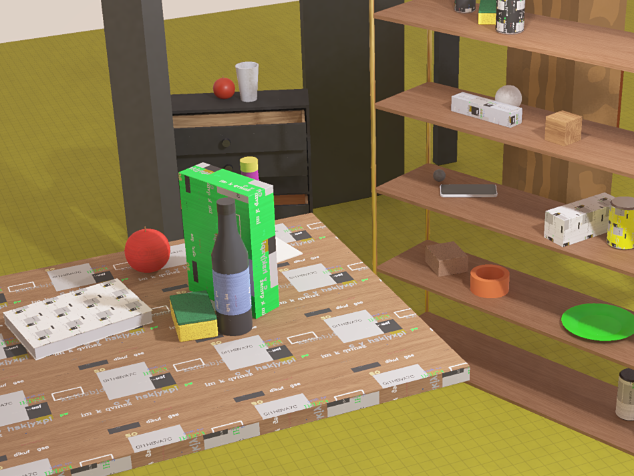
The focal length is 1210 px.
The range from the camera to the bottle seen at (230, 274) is 6.4 ft.
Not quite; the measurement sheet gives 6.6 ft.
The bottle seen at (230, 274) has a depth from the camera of 6.6 ft.
